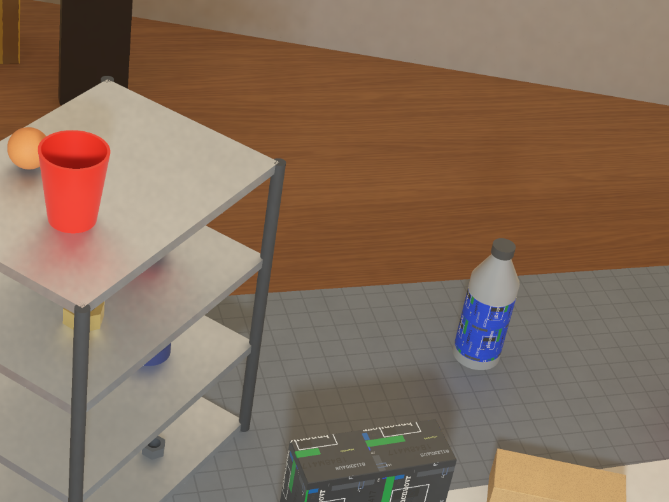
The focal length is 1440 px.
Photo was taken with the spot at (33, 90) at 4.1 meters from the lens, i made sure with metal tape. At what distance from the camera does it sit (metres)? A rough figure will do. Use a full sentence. Relative to the camera, the spot at (33, 90) sits at a depth of 4.1 meters.
